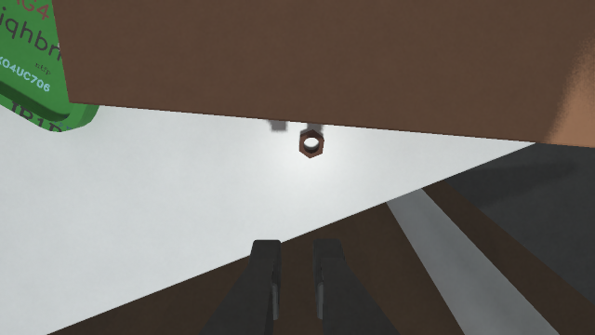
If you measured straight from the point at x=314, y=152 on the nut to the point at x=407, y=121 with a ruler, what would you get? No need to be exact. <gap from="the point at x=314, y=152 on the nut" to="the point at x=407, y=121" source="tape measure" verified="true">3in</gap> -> 3in
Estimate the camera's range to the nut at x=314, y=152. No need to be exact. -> 6in
